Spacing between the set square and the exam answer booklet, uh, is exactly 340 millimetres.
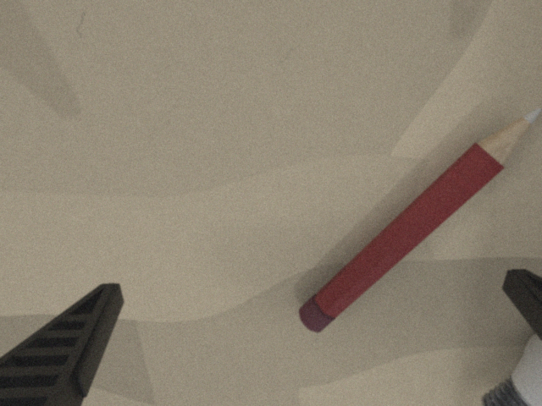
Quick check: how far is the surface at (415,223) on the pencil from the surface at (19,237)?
103 millimetres.
